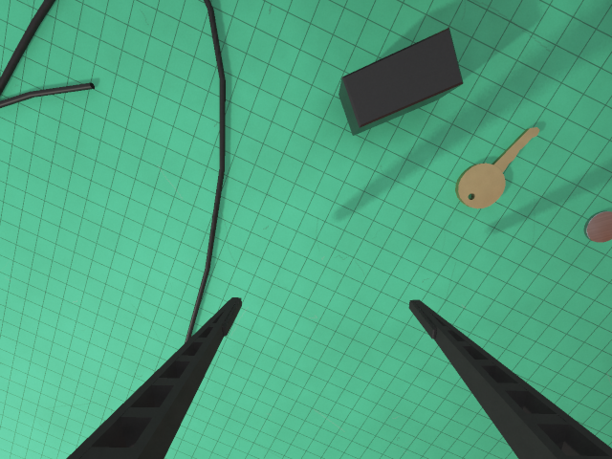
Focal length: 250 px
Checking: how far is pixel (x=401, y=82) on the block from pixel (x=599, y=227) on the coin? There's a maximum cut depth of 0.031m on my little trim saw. about 0.158m
